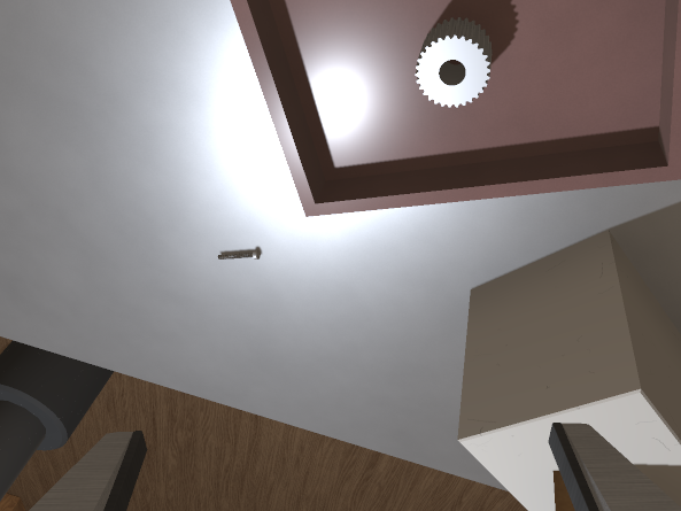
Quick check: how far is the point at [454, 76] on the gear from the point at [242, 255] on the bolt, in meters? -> ~0.164 meters
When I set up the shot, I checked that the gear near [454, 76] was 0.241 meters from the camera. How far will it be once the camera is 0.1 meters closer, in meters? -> 0.141 meters
